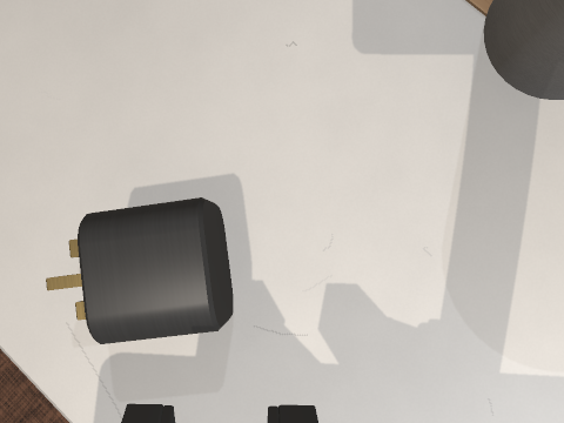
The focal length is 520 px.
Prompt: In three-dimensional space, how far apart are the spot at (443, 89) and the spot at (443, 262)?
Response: That's roughly 6.2cm.

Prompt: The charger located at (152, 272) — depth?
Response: Roughly 14.8cm.

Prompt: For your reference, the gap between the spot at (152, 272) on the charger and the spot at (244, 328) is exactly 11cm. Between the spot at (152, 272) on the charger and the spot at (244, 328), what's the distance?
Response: Straight line: 11cm.

